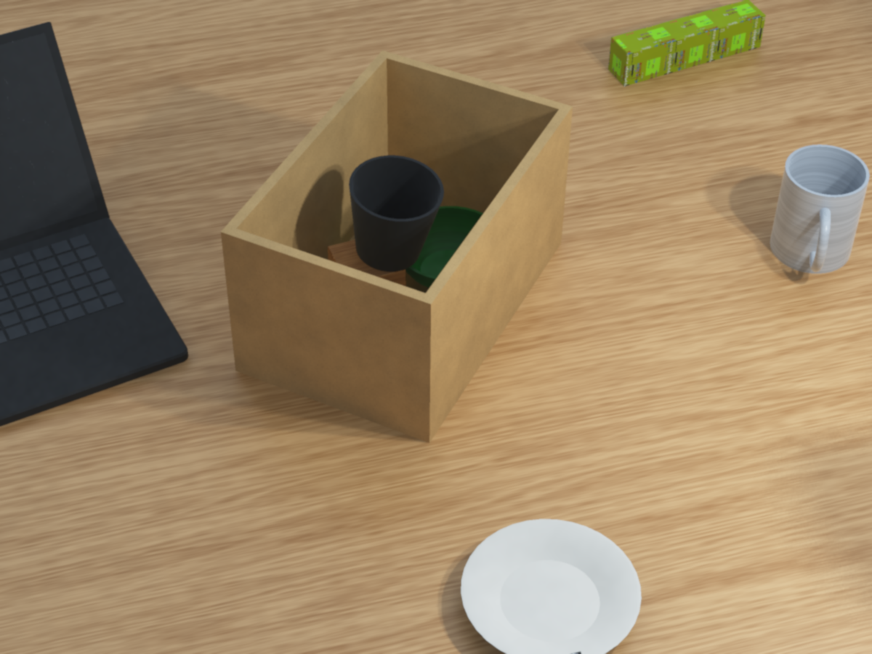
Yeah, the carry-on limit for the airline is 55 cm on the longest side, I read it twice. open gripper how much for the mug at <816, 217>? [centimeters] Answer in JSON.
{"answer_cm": 8}
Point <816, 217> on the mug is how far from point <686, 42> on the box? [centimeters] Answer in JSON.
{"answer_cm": 35}
